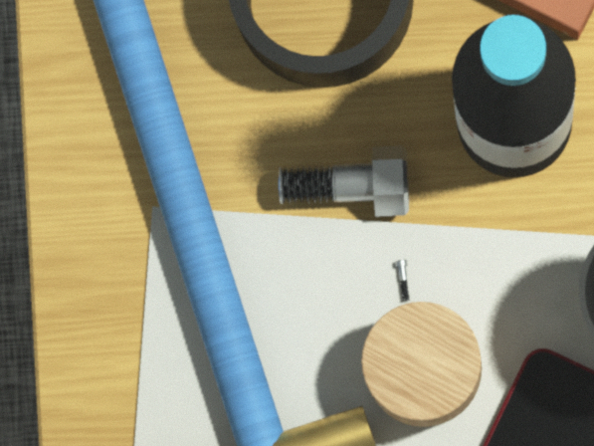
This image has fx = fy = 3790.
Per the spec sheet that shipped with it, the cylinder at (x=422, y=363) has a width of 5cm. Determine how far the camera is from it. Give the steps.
Real span ≈ 5.0 cm (given)
Edge pixels: (368, 388), (475, 340)
Apparent span = √((475 - 368)² + (388 - 340)²) = 117 px
Depth = focal length · real span / apparent span = 3790 · 5.0 / 117 = 162.0 cm
